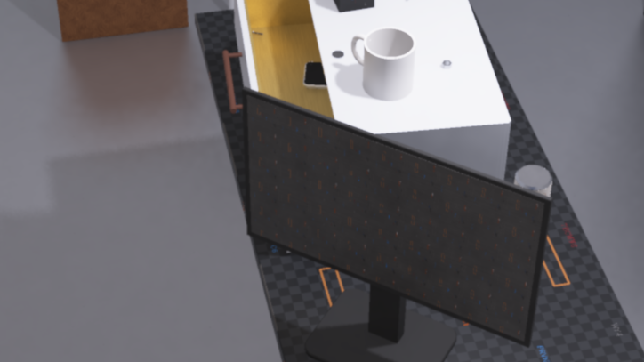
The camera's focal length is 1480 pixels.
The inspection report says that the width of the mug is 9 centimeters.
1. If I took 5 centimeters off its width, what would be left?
4 centimeters
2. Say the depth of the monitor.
227 centimeters
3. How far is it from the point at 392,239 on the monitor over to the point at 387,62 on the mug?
32 centimeters
